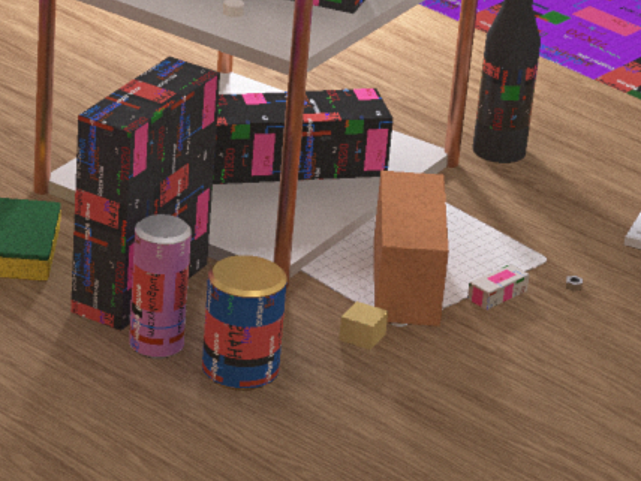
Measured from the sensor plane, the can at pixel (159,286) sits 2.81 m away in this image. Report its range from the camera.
2.81 m
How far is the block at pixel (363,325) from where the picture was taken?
2.9 m
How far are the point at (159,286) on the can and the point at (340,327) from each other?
0.22 m
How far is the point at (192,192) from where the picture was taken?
2.95 m
